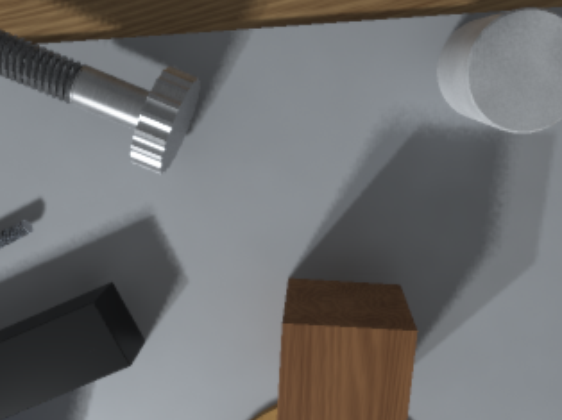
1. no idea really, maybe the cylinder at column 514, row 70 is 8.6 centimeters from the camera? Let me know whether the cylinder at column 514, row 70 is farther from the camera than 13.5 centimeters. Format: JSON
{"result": true}
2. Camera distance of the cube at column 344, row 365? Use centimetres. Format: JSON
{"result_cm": 22.6}
